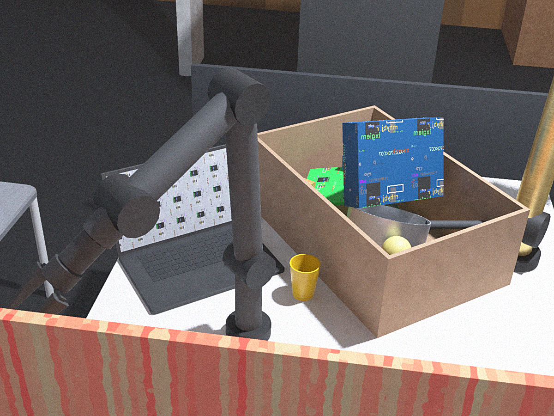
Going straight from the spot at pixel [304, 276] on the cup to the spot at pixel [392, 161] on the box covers 14 inches.
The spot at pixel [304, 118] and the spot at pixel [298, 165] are 18 inches apart.
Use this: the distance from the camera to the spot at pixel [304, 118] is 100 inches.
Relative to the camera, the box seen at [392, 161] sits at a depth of 70 inches.
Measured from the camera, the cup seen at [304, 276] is 67 inches away.
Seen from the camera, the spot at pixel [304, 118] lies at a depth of 100 inches.
